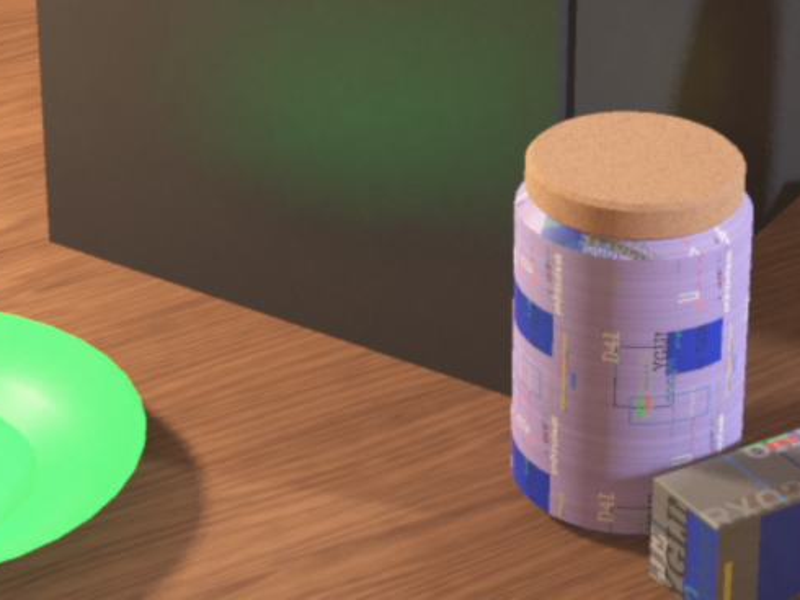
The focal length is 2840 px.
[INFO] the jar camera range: 103.6cm
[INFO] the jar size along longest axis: 15.9cm
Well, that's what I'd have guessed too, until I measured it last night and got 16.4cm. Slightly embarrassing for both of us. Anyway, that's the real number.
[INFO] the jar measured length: 16.4cm
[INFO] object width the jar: 8.7cm
